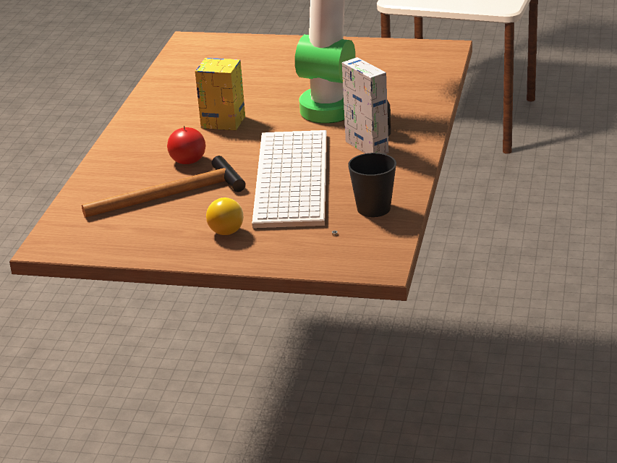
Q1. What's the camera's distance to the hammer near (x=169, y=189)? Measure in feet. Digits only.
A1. 8.7

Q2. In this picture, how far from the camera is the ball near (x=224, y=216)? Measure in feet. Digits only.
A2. 8.1

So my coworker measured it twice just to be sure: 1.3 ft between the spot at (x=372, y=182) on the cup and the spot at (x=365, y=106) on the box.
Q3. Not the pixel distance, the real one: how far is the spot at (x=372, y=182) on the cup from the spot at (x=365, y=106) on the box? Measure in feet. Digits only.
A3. 1.3

